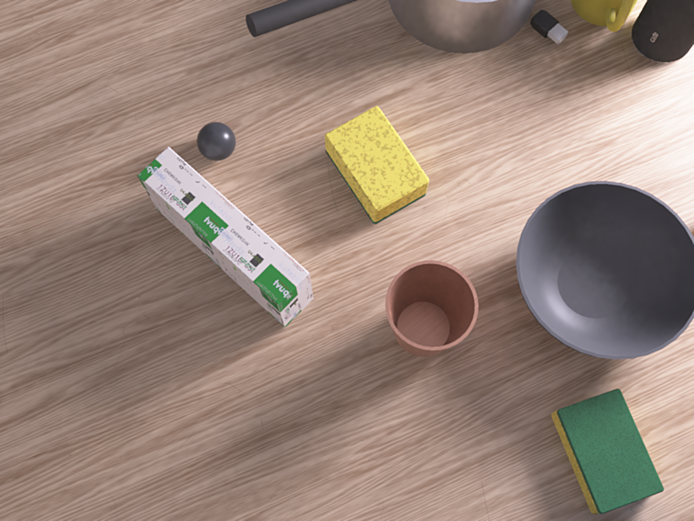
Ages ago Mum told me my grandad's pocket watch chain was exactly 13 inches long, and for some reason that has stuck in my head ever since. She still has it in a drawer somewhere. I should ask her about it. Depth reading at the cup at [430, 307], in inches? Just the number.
32
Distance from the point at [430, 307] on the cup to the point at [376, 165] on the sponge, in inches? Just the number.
6
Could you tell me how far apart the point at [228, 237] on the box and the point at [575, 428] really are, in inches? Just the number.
14
